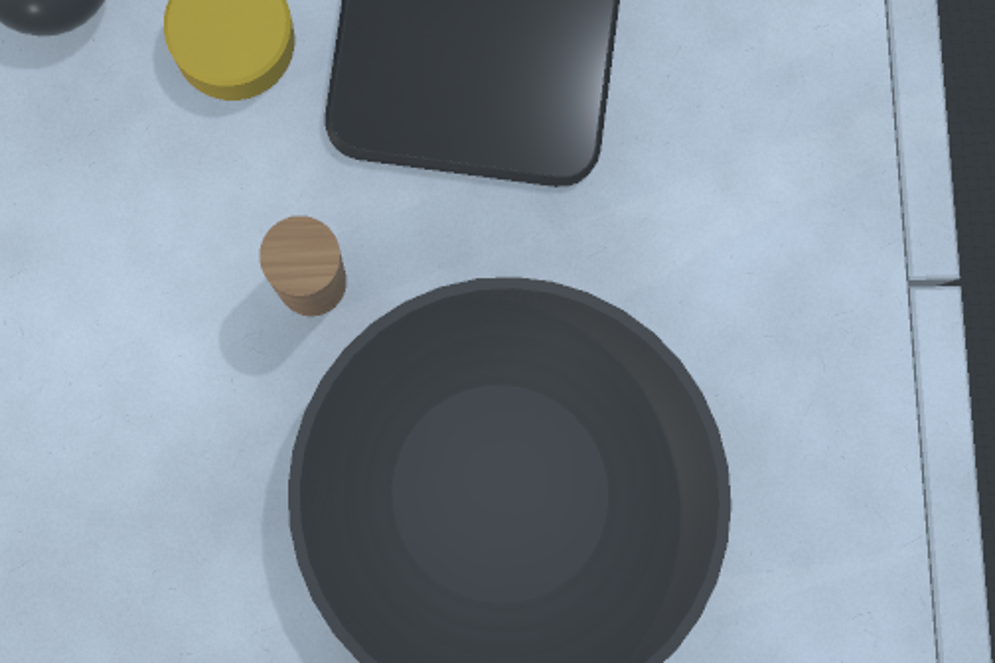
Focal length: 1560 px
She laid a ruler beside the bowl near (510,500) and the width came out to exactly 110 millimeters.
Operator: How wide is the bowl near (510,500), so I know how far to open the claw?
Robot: 110 millimeters
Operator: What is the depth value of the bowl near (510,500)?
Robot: approximately 421 millimeters
